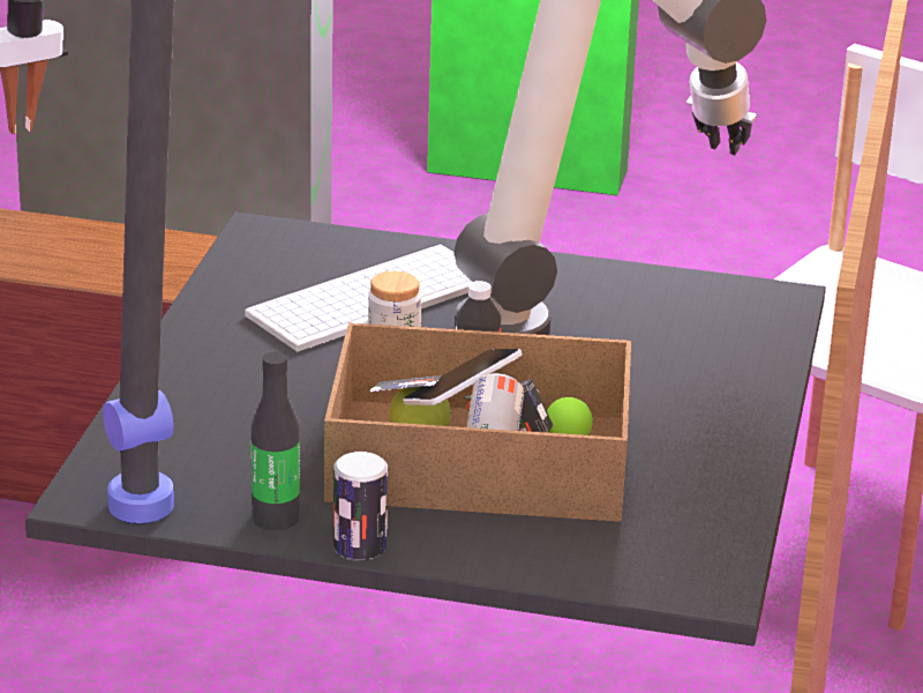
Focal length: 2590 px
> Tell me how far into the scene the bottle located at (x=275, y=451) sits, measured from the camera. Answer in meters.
About 3.19 m.
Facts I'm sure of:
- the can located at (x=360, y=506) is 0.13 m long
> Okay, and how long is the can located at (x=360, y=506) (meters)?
It's 0.13 m.
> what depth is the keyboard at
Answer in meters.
It's 3.63 m away.
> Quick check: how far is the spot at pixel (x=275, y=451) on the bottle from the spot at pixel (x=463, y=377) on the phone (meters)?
I get 0.29 m.
